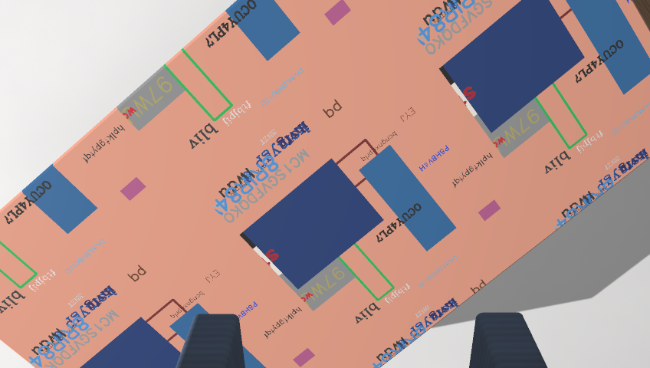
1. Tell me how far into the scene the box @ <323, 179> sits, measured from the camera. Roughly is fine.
Roughly 17cm
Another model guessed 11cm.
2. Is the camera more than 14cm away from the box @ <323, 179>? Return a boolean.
True
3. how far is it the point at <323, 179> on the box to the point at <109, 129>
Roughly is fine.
Roughly 7cm
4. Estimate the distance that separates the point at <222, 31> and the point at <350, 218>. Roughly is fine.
Roughly 7cm
